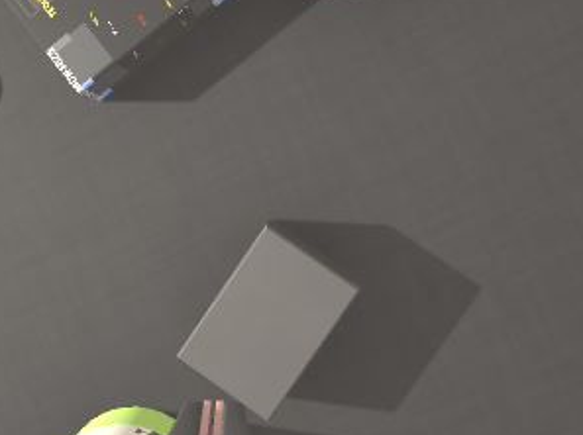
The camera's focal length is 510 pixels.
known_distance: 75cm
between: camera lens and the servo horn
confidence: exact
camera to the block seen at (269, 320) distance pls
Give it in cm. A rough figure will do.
19cm.
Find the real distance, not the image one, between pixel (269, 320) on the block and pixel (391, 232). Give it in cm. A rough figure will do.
6cm.
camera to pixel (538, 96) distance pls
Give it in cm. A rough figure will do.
20cm.
